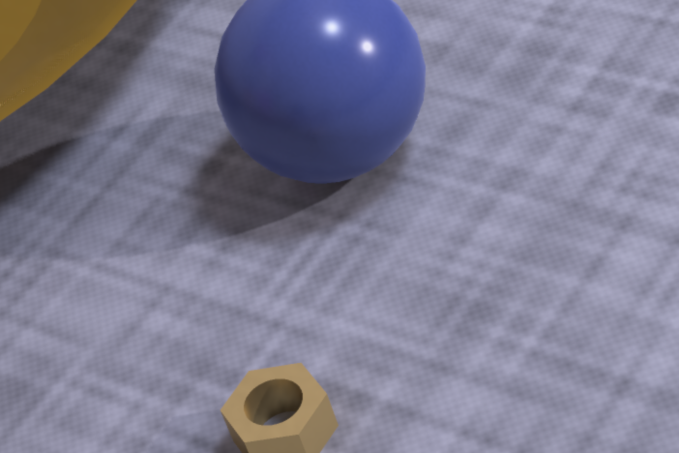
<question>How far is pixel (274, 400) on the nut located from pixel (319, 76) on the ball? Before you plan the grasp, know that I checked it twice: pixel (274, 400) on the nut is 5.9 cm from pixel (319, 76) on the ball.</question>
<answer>5.9 cm</answer>
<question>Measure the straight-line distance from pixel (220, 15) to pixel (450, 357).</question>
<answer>12.2 cm</answer>
